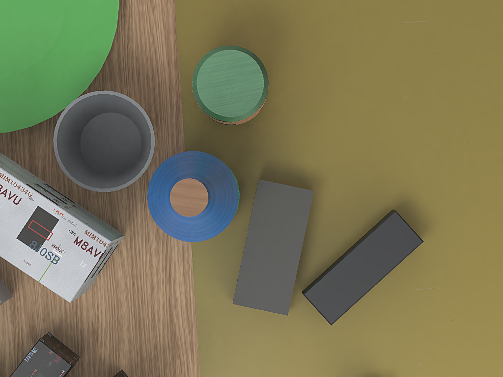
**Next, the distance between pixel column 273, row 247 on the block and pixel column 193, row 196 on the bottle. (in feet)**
0.9

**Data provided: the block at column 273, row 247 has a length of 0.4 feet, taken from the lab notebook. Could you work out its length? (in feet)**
0.4

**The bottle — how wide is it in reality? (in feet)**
0.3

